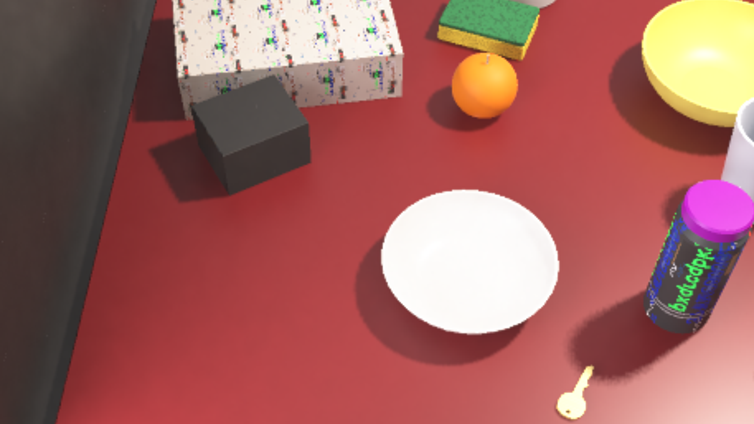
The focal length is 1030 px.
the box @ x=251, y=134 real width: 102 mm
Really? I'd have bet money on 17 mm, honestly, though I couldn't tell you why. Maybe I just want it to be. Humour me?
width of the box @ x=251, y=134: 102 mm
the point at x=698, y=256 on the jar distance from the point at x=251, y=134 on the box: 423 mm
